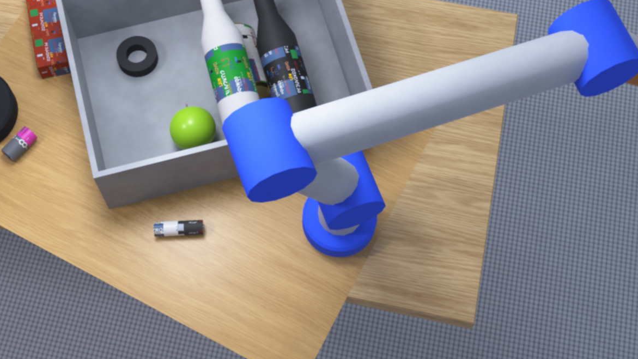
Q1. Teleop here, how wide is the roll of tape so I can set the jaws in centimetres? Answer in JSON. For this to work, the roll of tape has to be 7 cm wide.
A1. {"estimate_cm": 6}

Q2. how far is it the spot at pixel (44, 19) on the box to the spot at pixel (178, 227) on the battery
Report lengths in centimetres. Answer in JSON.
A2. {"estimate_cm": 40}

